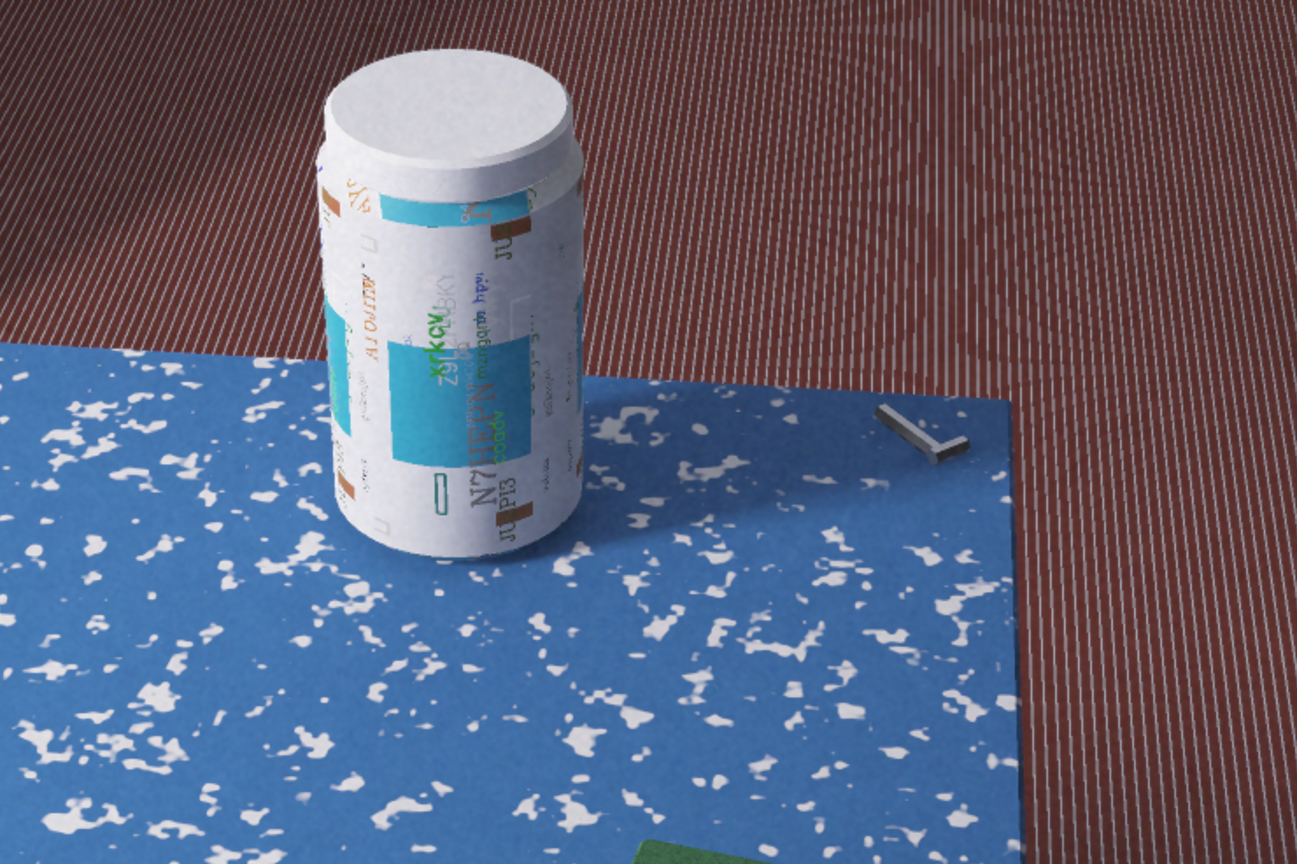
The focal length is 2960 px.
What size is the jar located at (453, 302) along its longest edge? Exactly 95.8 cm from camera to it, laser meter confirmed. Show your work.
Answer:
Depth = 95.8 cm, as given
Edge pixels: (450, 49), (450, 559)
Size in the image = 559 - 49 = 510 px
Physical size = depth × size in the image / focal length = 95.8 × 510 / 2960 = 16.5 cm
